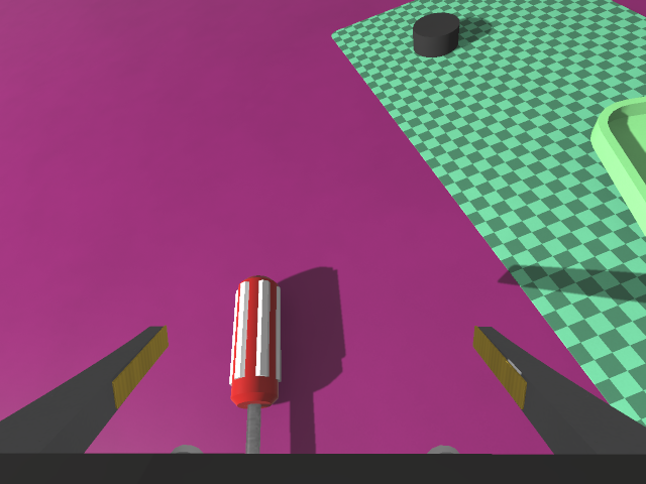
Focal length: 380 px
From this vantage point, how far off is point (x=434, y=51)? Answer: 31 cm
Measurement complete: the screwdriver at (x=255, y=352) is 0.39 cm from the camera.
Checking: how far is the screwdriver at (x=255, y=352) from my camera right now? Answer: 0.39 cm can't be right. It looks like about 17.9 cm.
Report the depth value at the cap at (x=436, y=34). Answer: 30.1 cm
